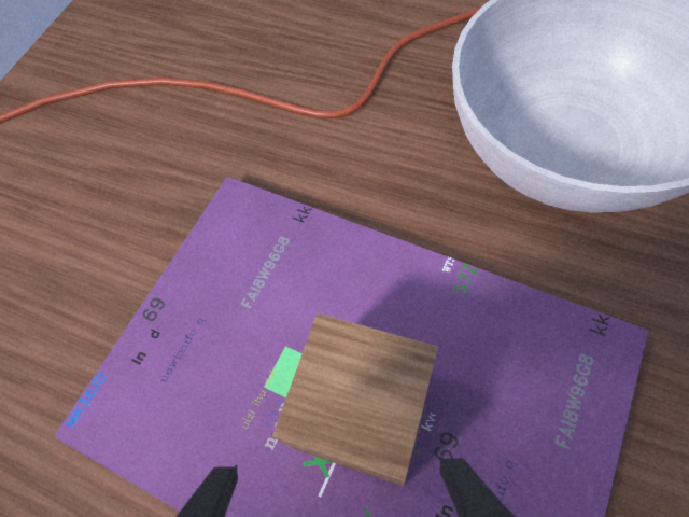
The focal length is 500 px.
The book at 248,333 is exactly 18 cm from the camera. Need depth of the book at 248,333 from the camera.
18 cm.
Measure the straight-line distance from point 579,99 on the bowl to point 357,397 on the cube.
16.9 cm.
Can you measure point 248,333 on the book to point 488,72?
14.5 cm.
